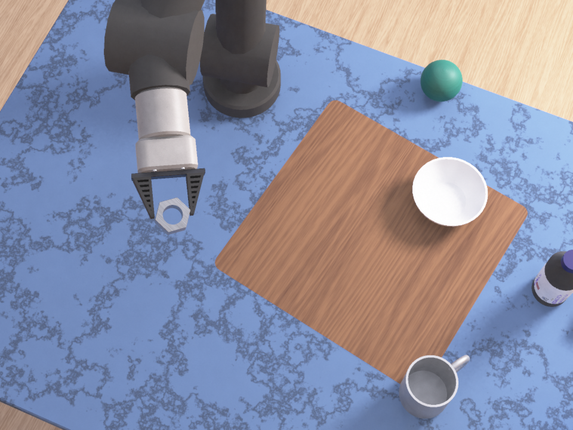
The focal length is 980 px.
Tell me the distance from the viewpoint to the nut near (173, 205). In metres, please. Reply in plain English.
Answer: The camera is 1.185 m from the nut near (173, 205).
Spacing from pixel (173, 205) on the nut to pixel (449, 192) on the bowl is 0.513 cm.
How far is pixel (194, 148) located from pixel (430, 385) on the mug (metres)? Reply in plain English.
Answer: Close to 0.498 m.
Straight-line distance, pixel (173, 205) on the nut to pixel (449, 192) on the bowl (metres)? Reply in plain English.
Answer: About 0.513 m, going by the photo. Is 0.513 cm a typo?
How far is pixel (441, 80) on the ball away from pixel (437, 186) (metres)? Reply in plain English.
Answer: Around 0.165 m.
